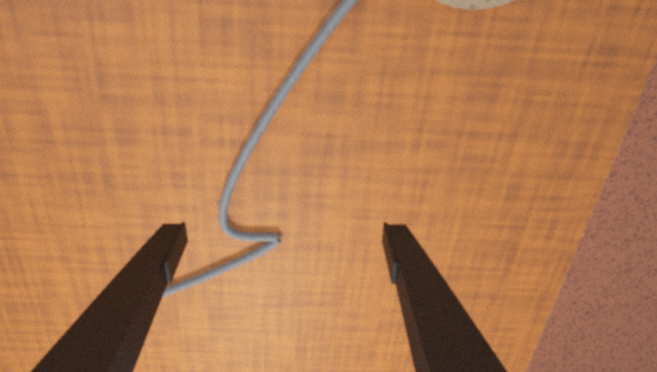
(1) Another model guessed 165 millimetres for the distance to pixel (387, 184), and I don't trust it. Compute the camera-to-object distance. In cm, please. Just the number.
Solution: 27.6
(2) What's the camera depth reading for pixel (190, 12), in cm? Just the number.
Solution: 21.6
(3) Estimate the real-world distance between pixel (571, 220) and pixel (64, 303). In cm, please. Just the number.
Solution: 35
